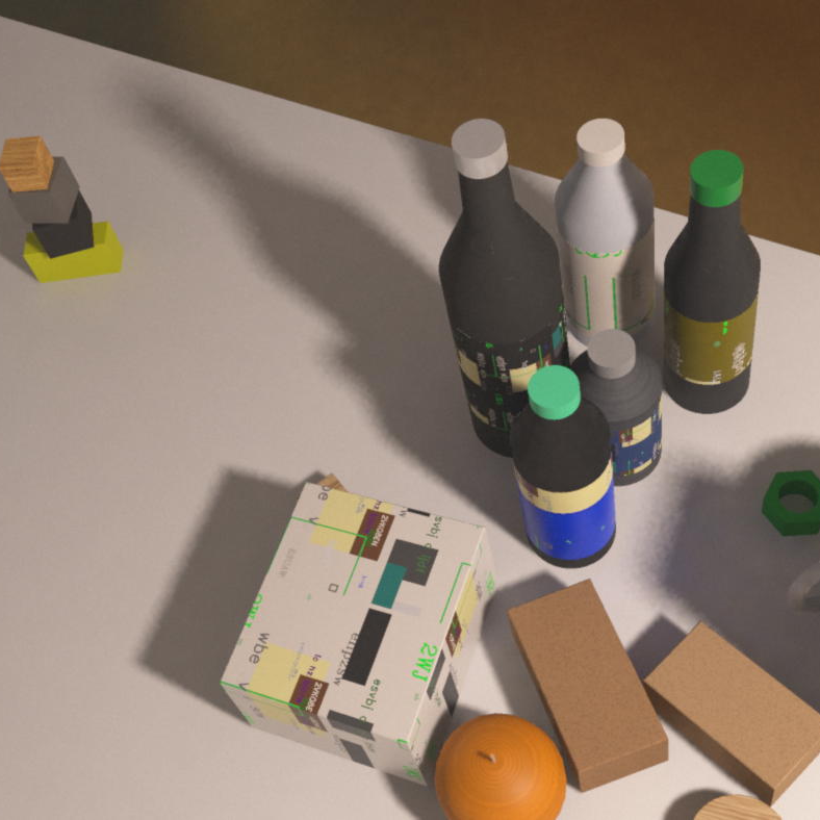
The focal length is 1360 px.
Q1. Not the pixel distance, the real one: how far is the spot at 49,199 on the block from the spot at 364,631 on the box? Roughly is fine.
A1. Approximately 46 centimeters.

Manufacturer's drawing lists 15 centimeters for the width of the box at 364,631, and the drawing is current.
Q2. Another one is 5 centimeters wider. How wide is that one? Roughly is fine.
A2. 20 centimeters.

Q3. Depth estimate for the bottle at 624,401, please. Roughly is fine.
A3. Approximately 90 centimeters.

